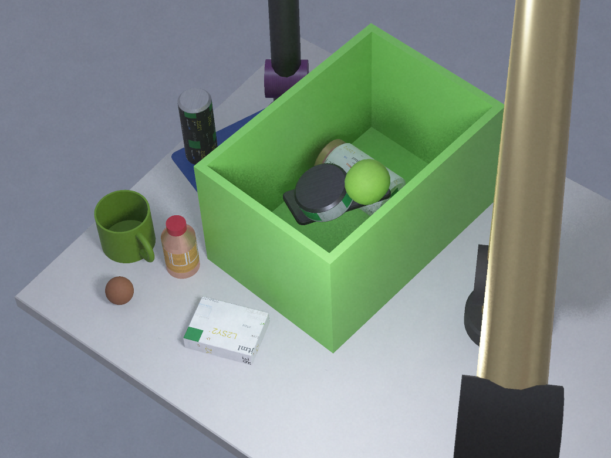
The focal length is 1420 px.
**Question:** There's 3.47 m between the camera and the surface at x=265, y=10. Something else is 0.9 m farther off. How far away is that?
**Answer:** 4.37 m

